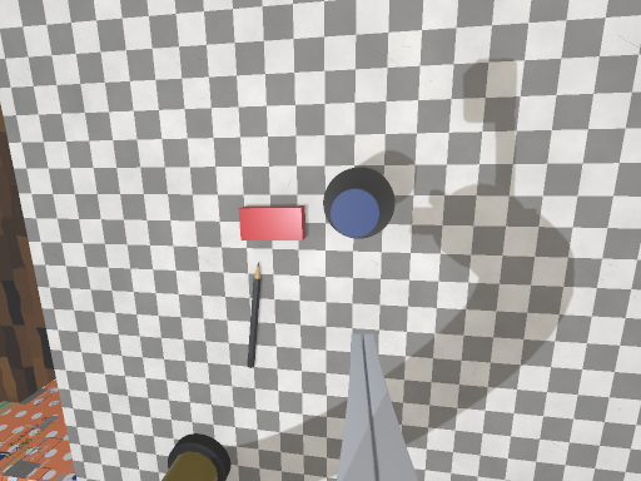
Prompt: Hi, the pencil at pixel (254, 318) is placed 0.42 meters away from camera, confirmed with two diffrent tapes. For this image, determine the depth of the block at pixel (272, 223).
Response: 0.378 meters.

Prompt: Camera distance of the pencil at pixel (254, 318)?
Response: From what you told me, 0.42 meters.

